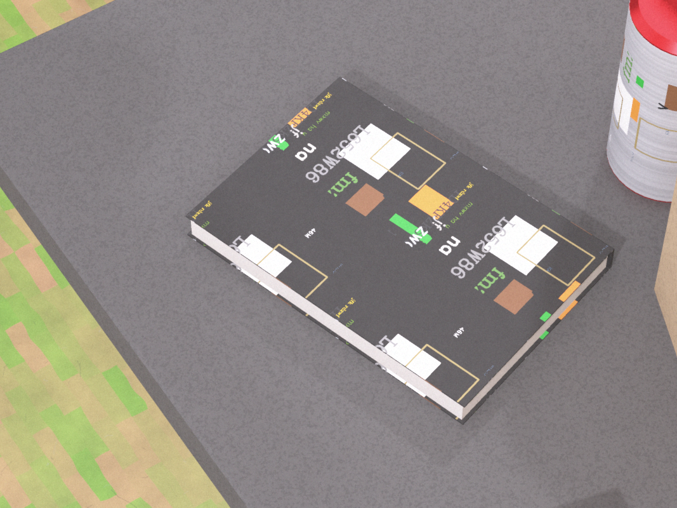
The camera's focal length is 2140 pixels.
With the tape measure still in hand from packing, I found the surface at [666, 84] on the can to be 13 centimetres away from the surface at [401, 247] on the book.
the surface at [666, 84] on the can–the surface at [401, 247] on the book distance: 13 centimetres
